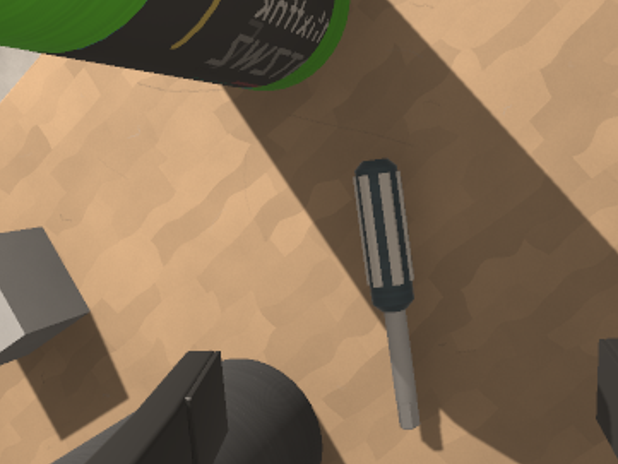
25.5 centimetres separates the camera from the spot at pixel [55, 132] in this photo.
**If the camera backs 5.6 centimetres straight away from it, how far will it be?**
31.1 centimetres

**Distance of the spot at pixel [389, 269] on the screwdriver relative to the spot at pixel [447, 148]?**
roughly 4.3 centimetres

